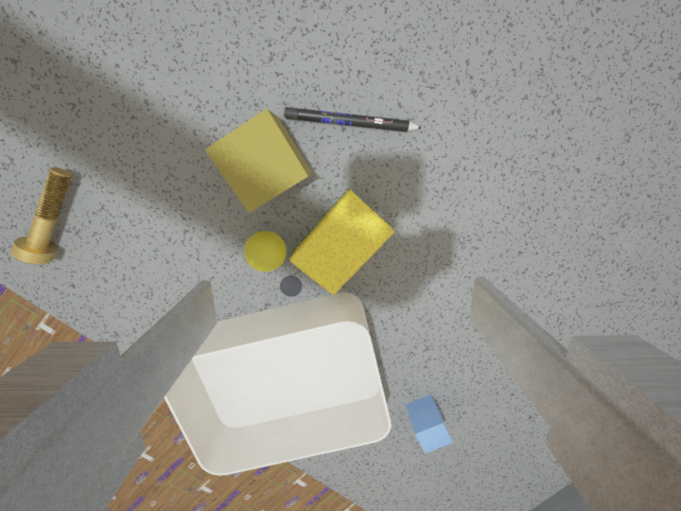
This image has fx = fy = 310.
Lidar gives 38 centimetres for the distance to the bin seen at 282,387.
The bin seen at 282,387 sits 38 centimetres from the camera.
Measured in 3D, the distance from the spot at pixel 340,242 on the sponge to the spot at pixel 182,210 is 16 centimetres.
